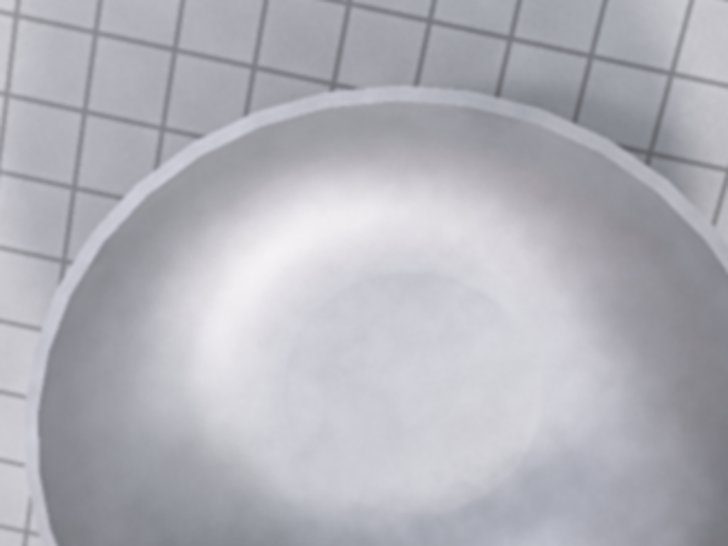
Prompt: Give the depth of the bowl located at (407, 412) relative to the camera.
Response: 241 millimeters

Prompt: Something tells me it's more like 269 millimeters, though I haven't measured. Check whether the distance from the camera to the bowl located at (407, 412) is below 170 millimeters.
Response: no

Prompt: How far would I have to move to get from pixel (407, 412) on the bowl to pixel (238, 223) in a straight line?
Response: 67 millimeters

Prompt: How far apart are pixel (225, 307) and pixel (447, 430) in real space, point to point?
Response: 66 millimeters

